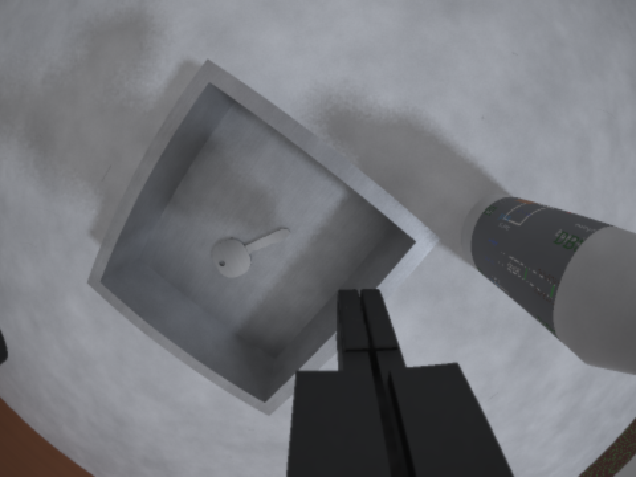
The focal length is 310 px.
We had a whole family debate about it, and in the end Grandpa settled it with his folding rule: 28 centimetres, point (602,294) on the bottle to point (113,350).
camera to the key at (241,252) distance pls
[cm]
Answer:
16.5
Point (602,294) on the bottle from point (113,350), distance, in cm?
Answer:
28
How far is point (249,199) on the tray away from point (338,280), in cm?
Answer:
6.5
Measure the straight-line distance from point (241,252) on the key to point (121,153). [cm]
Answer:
9.7
